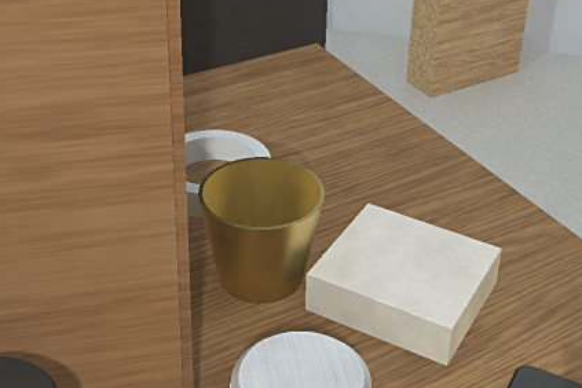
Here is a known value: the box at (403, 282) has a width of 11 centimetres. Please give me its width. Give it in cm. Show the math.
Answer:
Actual size: about 11.0 cm (your figure)
No estimate is needed, so the answer is 11.0 cm.
